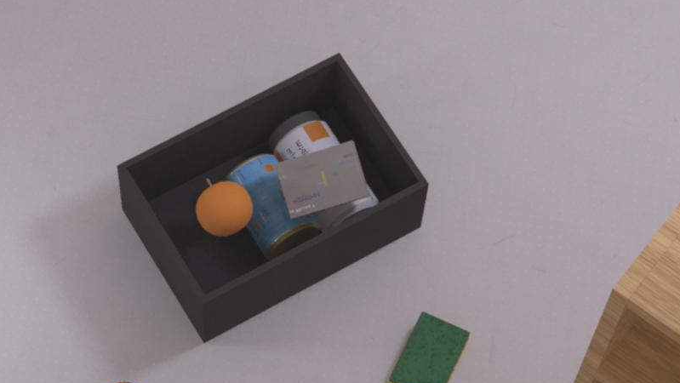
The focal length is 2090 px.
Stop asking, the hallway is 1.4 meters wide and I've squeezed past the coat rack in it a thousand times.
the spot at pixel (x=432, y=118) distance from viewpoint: 2.59 meters
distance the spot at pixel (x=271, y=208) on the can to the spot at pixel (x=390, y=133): 0.16 meters
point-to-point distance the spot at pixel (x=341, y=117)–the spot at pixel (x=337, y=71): 0.09 meters
